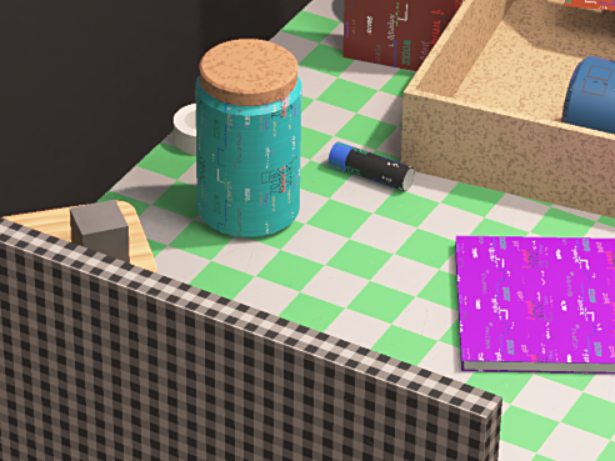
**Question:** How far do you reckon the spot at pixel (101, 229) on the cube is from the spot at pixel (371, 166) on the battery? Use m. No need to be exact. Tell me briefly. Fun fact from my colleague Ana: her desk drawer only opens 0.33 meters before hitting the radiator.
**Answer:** About 0.4 meters, straight-line.

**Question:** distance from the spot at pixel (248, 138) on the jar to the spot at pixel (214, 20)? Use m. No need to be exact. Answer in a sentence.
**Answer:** My estimate is 0.9 meters.

